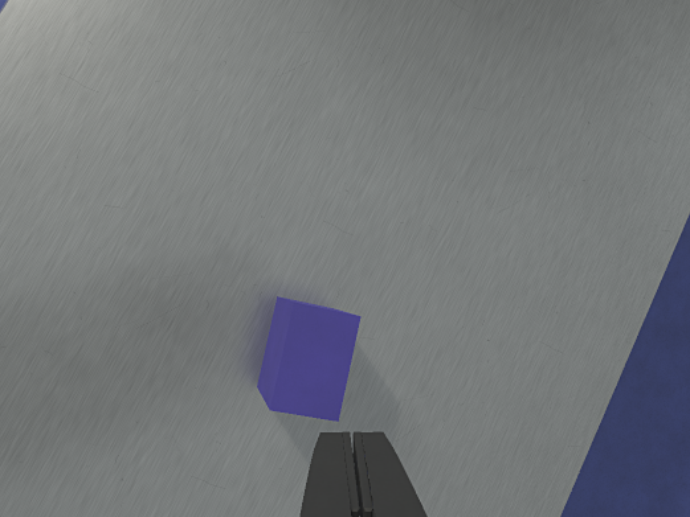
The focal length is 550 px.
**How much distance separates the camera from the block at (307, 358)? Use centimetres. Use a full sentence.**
The range from the camera to the block at (307, 358) is 31 cm.

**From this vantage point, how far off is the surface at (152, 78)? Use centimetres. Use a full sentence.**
Along the camera's viewing axis, the surface at (152, 78) is 34.7 cm out.

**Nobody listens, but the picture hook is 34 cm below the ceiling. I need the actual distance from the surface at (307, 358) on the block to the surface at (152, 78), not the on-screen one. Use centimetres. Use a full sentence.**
The surface at (307, 358) on the block and the surface at (152, 78) are 20.3 cm apart.

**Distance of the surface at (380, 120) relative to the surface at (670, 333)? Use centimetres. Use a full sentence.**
A straight line from the surface at (670, 333) to the surface at (380, 120) would be 109.1 cm long.

